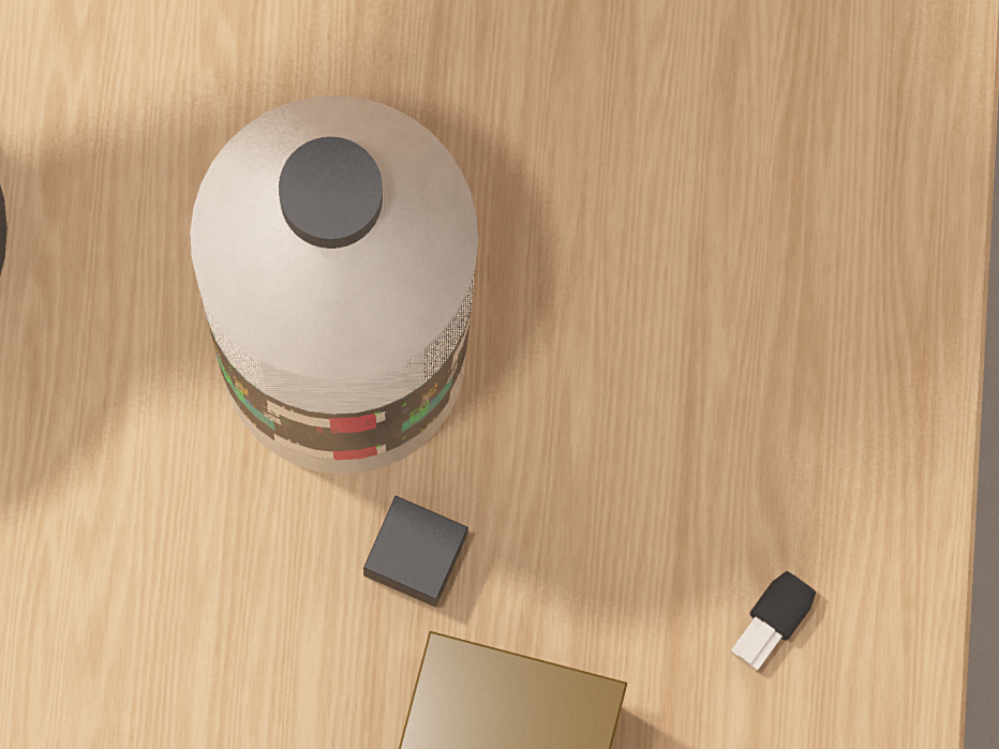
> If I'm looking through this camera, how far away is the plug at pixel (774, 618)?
1.54 meters
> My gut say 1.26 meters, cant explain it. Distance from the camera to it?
1.54 meters
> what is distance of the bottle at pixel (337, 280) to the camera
1.29 meters
